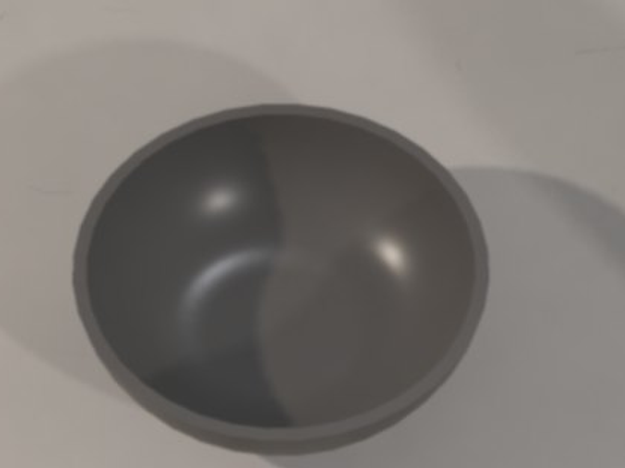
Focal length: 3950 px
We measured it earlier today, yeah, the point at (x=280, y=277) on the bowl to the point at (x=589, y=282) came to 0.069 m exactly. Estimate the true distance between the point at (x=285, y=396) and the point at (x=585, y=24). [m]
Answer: 0.129
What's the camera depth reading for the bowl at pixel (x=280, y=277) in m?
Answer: 0.876
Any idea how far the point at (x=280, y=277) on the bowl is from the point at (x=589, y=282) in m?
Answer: 0.069
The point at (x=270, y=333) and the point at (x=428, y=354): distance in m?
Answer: 0.037
